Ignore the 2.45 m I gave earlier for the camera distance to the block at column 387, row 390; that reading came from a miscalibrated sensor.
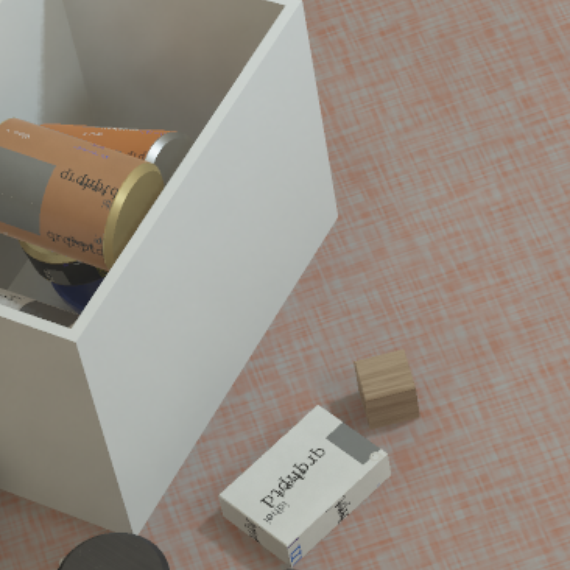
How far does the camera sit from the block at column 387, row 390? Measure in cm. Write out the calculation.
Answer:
Real span ≈ 3.6 cm
Edge pixels: (360, 396), (413, 383)
Span in pixels = √((413 - 360)² + (396 - 383)²) = 55 px
Focal length ≈ 2860 px
Distance = focal length · real span / span in pixels = 2860 · 3.6 / 55 = 187.2 cm
